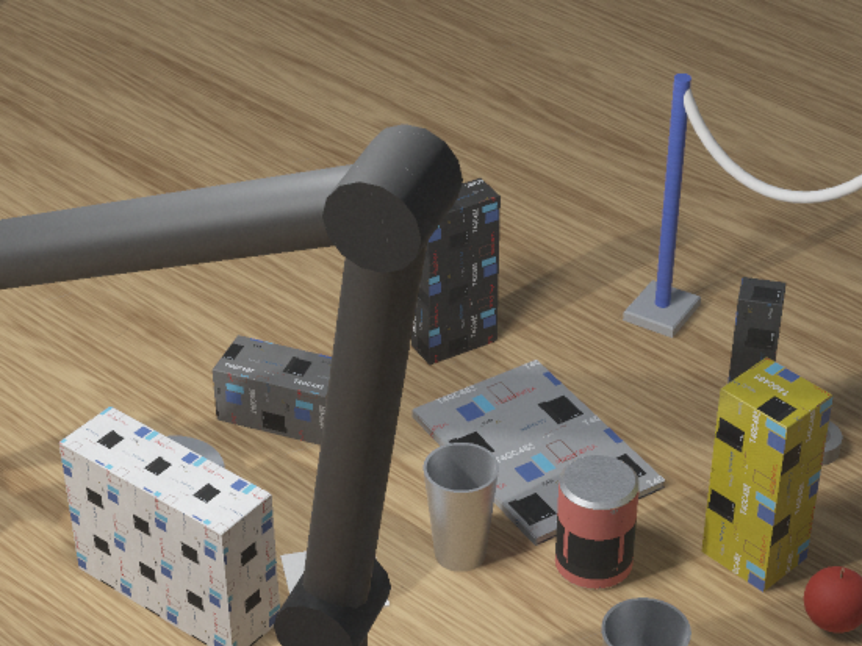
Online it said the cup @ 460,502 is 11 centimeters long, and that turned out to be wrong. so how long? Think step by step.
Depth ≈ 185.4 cm
Endpoints: (461, 443), (461, 571)
Apparent size = 571 − 443 = 128 px
Focal length ≈ 1970 px
Real size = depth × apparent size / focal length = 185.4 × 128 / 1970 = 12.0 cm
